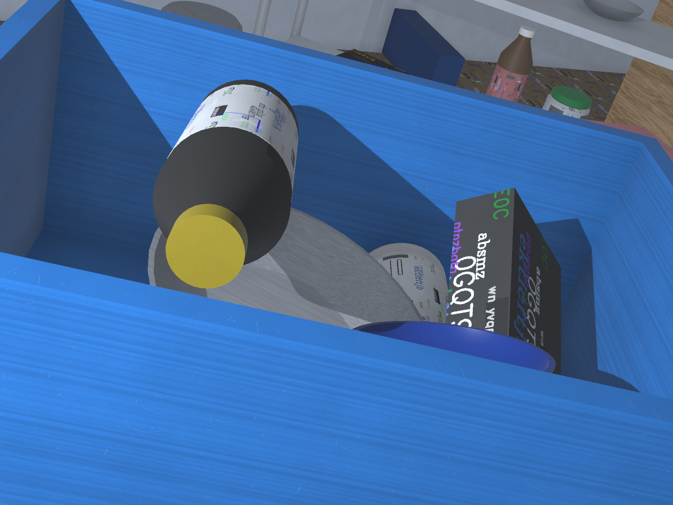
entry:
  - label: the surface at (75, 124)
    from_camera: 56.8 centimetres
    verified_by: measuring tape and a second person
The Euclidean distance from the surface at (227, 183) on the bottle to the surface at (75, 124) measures 25.2 centimetres.
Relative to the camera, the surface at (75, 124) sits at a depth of 56.8 centimetres.
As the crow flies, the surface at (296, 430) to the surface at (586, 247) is 35.4 centimetres.
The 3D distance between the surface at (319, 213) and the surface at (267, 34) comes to 311.8 centimetres.
